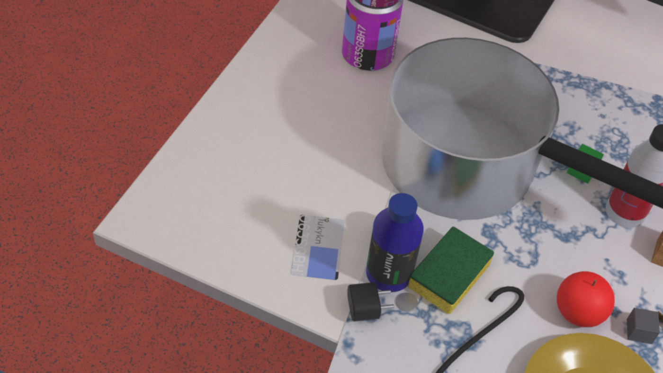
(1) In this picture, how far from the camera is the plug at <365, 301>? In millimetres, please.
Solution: 977
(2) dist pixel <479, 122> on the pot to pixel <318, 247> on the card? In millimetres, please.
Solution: 294
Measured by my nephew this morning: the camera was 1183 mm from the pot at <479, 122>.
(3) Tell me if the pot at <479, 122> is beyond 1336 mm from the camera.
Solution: Nope.
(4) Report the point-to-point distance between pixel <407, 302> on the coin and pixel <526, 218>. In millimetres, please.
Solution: 197
